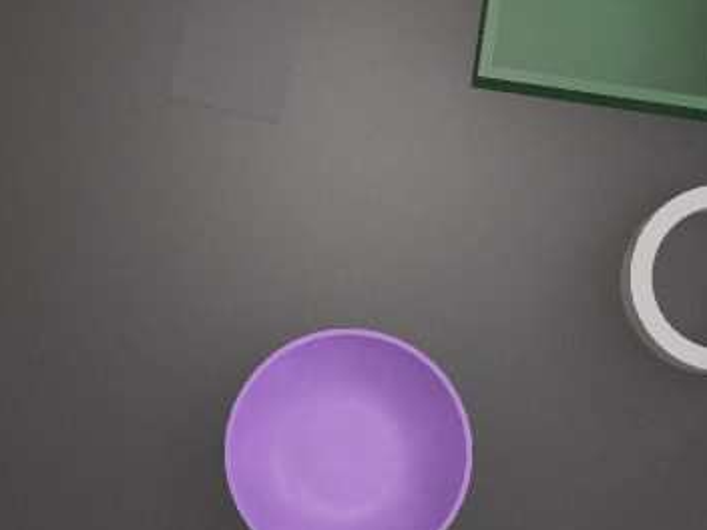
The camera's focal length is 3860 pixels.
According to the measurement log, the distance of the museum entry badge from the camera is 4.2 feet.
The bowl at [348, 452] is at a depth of 6.8 feet.
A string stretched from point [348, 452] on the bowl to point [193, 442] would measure 0.3 feet.
